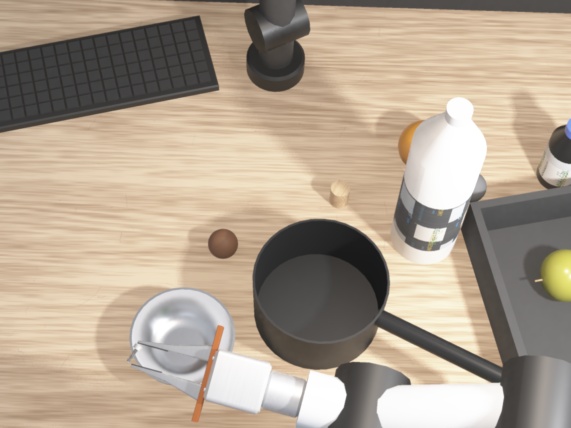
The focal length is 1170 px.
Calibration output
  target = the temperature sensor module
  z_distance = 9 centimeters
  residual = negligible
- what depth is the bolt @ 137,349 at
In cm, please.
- The bolt @ 137,349 is at a depth of 125 centimeters.
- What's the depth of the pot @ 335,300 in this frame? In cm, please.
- The pot @ 335,300 sits 153 centimeters from the camera.
